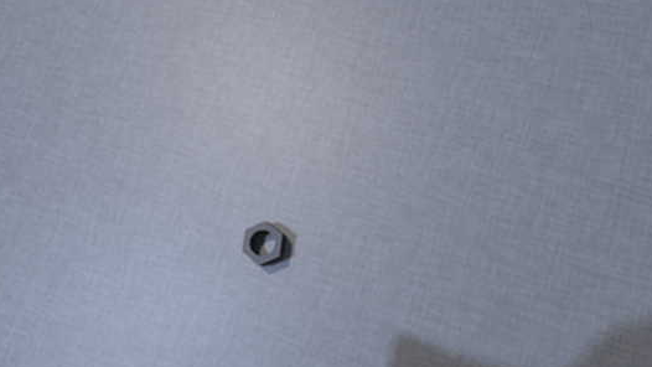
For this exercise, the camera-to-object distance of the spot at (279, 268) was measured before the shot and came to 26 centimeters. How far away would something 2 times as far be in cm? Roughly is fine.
52 centimeters
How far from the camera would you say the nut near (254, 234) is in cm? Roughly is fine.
26 centimeters
